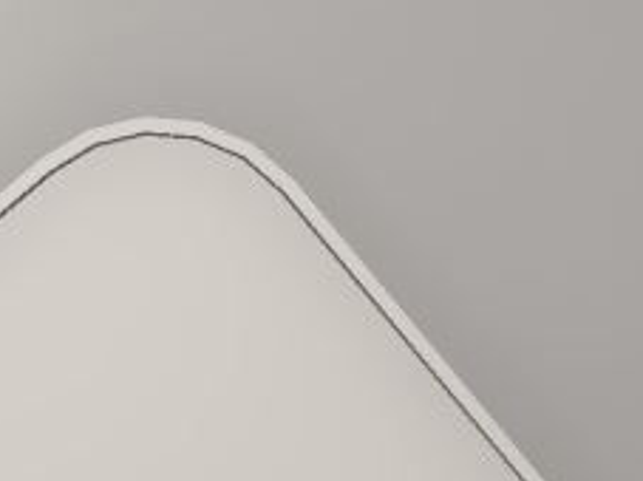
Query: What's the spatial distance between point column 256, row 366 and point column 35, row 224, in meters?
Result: 0.046 m
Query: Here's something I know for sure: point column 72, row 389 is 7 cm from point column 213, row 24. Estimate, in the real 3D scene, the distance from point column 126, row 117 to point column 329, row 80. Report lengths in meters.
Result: 0.037 m
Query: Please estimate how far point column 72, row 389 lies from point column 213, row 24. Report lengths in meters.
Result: 0.07 m
